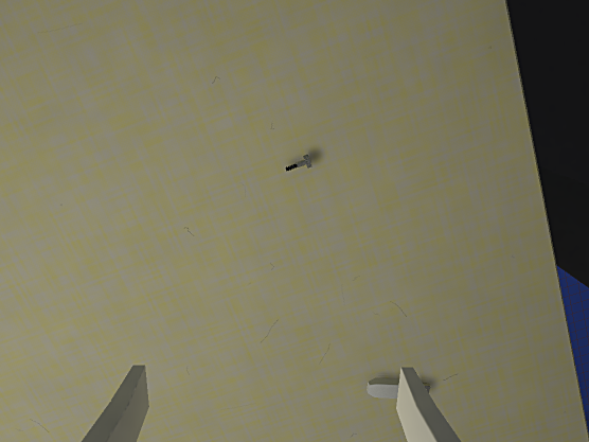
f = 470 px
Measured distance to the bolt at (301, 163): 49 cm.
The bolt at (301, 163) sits 49 cm from the camera.
